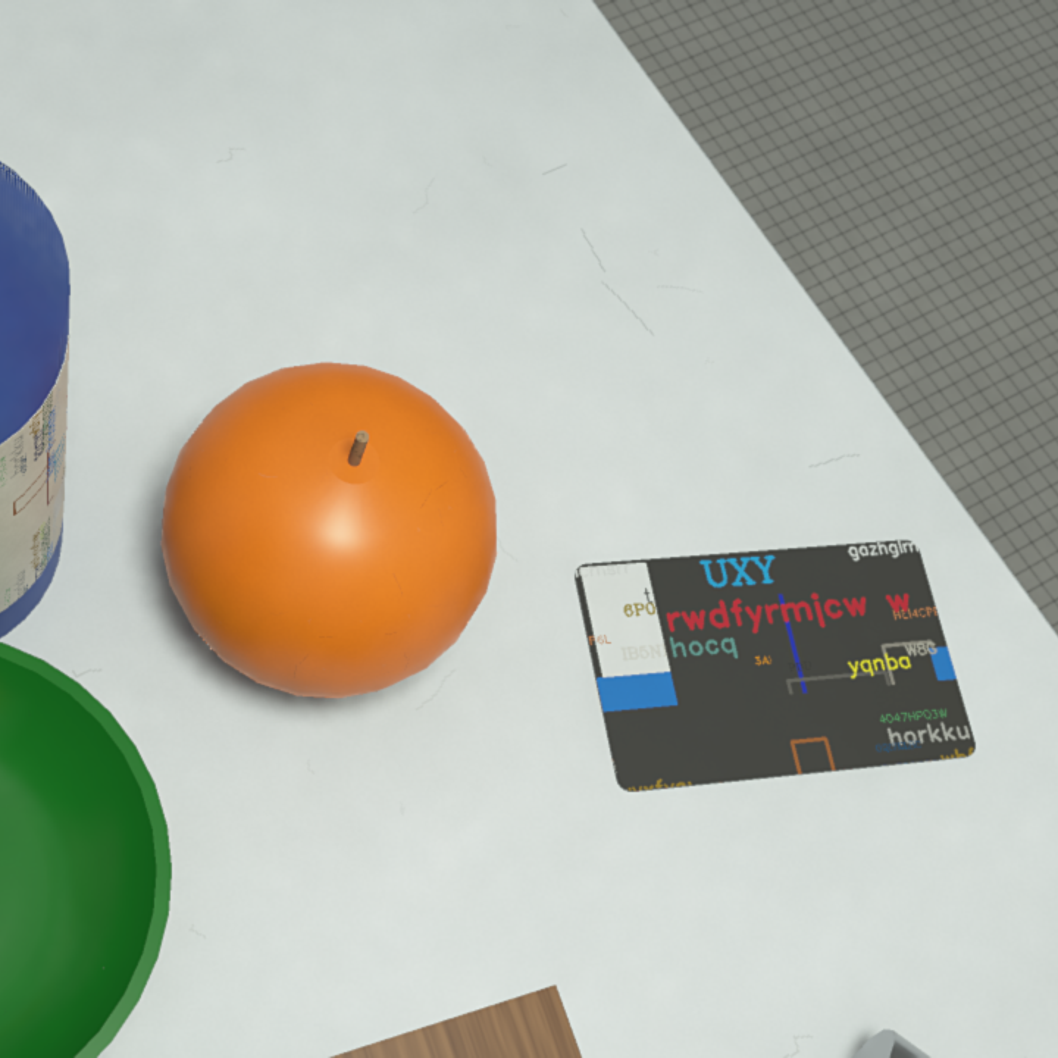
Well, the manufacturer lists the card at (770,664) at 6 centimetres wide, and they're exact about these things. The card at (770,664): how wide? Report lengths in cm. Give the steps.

Actual size ≈ 6.0 cm, as given
So the width is 6.0 cm.
